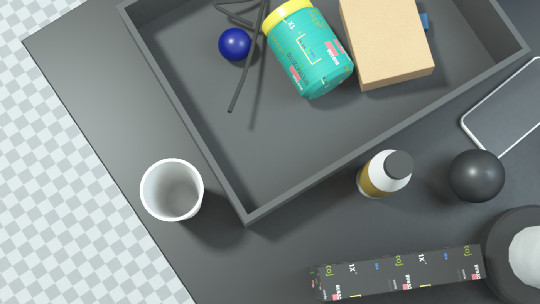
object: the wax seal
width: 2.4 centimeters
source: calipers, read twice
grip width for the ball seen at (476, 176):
6.5 centimeters
